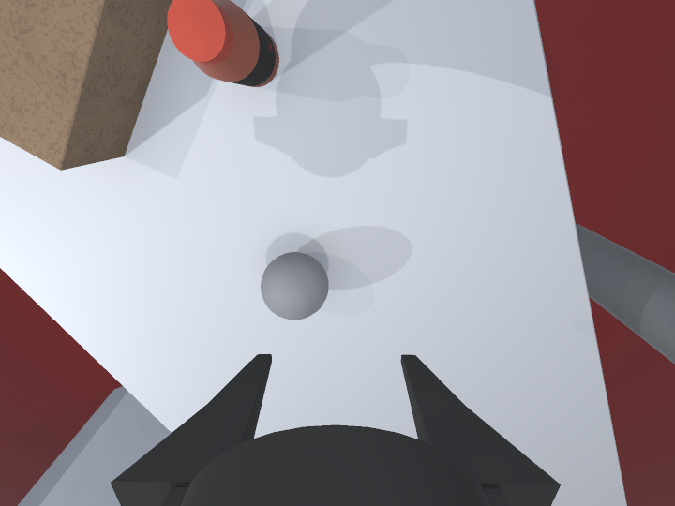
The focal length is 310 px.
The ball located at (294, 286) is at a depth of 27.7 cm.
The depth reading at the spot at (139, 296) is 36.2 cm.
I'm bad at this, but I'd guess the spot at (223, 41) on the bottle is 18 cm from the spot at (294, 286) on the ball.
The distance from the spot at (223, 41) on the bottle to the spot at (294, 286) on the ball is 18.2 cm.
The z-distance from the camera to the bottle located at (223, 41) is 16.3 cm.
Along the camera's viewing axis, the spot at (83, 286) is 35.8 cm out.
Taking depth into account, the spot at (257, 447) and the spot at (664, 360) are 194.3 cm apart.
